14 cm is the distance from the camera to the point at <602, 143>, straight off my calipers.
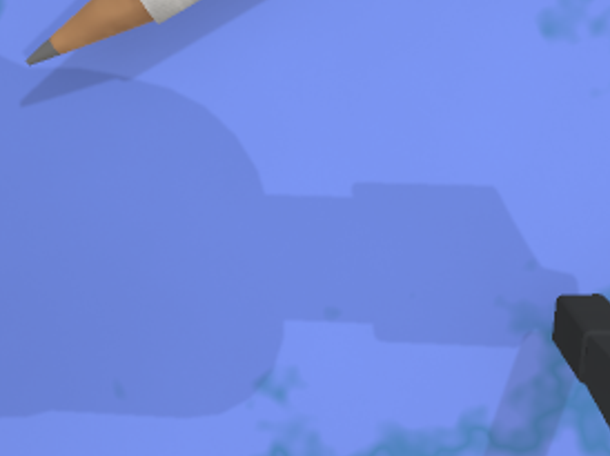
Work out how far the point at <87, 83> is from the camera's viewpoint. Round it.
15 cm

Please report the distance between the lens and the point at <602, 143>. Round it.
14 cm

